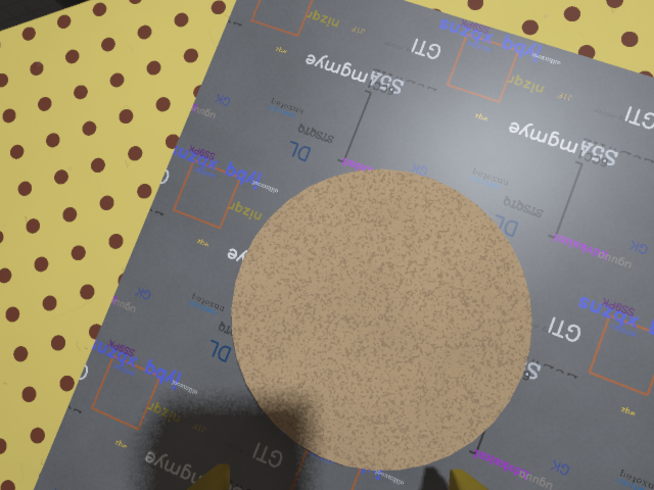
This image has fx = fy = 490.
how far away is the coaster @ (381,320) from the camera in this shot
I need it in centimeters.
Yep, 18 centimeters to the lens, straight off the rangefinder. 18
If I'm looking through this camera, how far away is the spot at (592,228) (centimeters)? 18
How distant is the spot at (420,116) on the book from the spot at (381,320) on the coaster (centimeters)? 8
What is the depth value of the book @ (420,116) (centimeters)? 19
